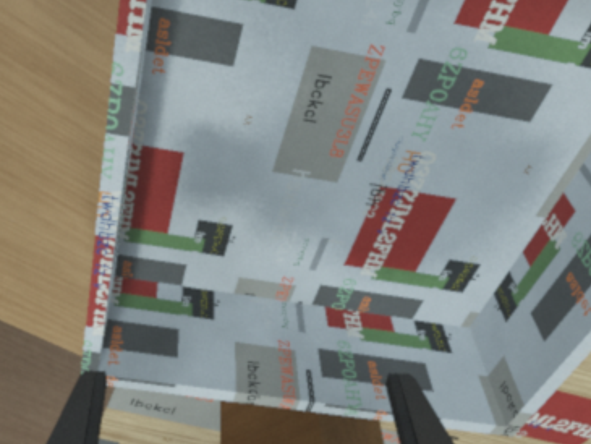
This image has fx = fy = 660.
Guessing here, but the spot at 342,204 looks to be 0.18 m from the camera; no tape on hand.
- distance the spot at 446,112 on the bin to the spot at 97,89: 0.136 m.
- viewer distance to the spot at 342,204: 0.293 m.
